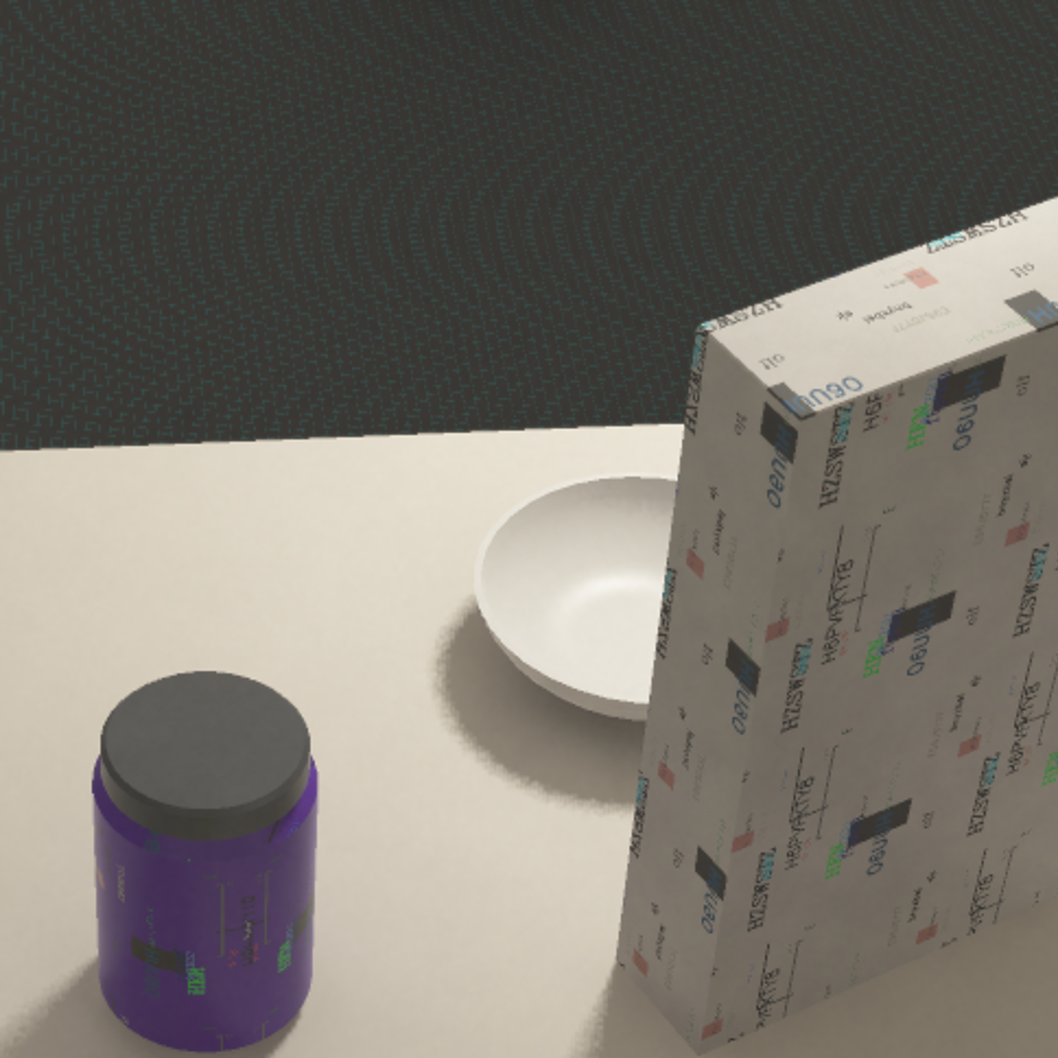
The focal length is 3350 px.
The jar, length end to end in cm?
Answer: 13.7cm
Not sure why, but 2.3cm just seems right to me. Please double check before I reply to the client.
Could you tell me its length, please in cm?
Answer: 13.7cm
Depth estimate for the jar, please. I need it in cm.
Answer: 112.8cm
